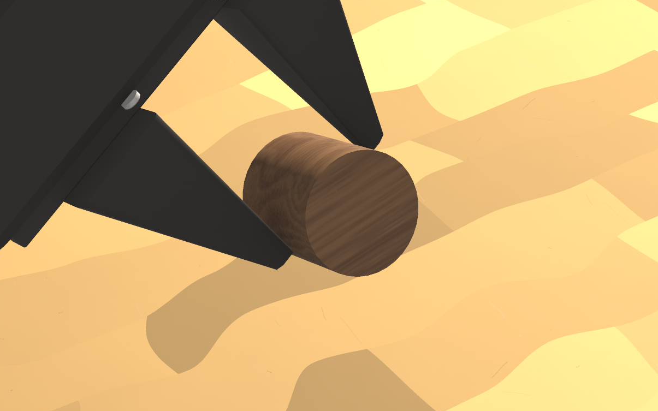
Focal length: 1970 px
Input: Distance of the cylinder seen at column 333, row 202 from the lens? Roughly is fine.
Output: 48 centimeters
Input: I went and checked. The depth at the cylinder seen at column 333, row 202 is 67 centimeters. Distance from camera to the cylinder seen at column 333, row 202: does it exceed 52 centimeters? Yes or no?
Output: yes
